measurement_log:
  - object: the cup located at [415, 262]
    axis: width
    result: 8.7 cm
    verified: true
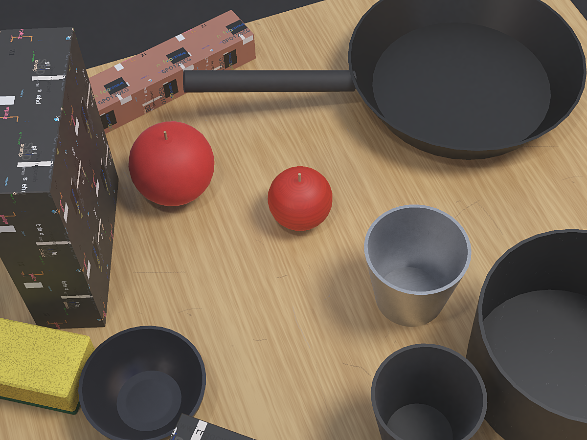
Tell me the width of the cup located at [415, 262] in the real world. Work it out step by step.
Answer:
Real size = 8.7 cm, as given
Answer: 8.7 cm
